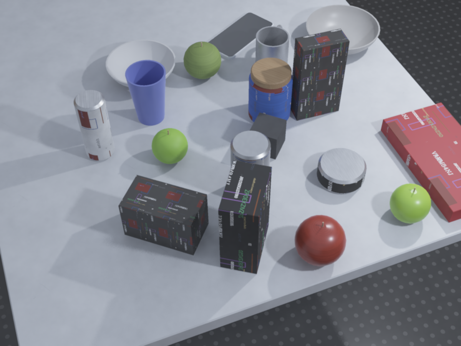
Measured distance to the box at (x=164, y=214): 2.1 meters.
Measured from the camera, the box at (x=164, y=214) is 2.1 meters away.
